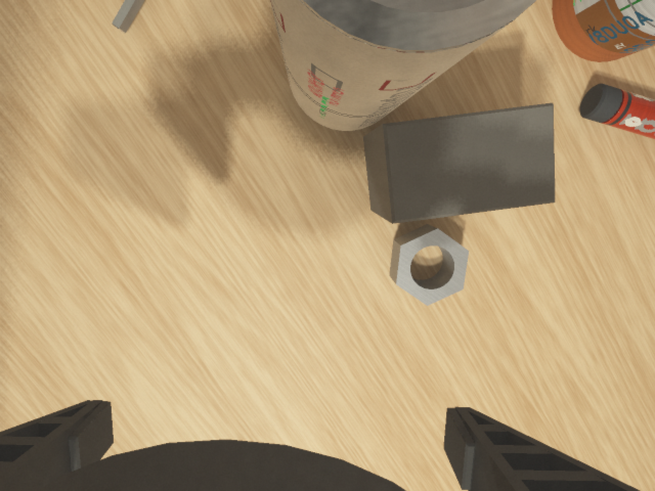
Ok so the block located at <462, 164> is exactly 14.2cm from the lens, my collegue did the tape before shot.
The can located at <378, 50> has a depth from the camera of 6.5cm.
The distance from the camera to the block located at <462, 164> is 14.2cm.
